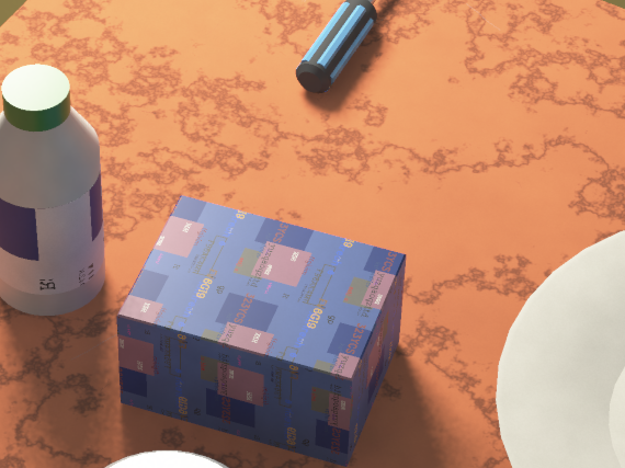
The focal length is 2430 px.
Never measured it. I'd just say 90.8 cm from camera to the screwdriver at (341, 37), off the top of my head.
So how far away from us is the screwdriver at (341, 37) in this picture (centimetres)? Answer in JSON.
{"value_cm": 126}
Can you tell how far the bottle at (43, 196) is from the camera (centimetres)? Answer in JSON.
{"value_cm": 109.1}
